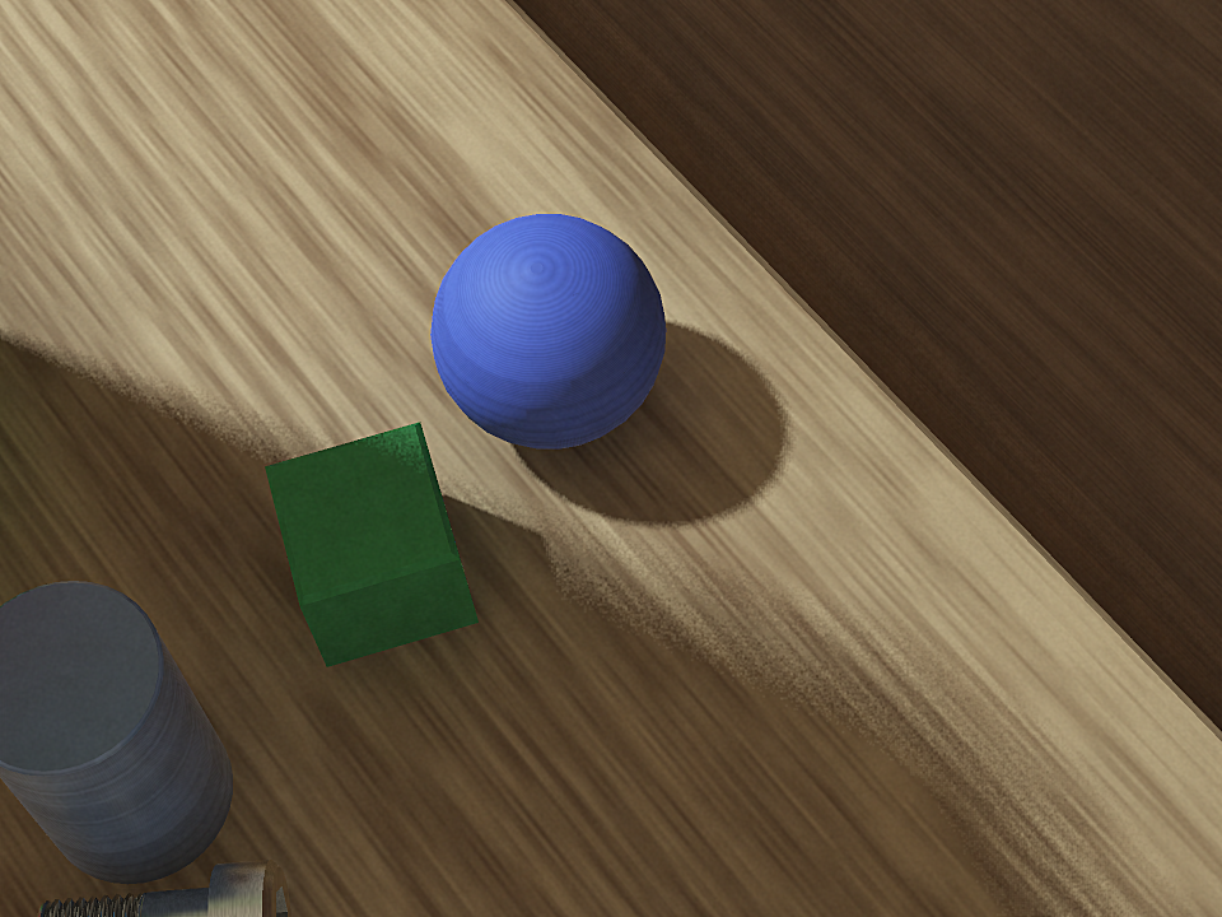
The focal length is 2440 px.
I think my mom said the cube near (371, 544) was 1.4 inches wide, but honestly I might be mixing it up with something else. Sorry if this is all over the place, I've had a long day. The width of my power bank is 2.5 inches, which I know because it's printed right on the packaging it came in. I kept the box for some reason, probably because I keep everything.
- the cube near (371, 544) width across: 1 inch
